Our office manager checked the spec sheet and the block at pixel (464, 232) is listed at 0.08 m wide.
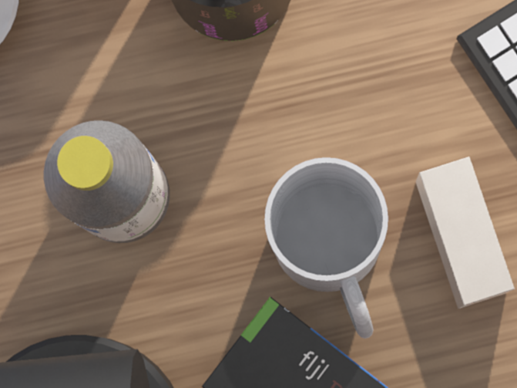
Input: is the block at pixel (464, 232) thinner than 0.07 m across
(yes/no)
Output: No
